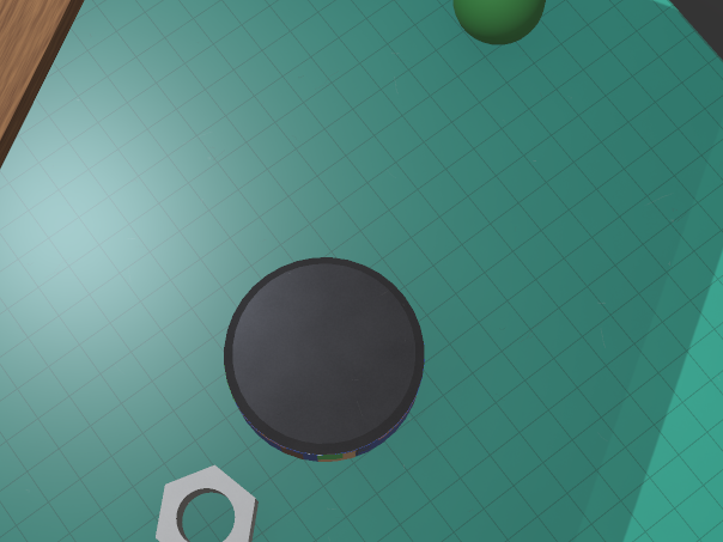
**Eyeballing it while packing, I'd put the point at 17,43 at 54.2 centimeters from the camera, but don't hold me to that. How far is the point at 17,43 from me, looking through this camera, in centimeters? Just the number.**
59.7

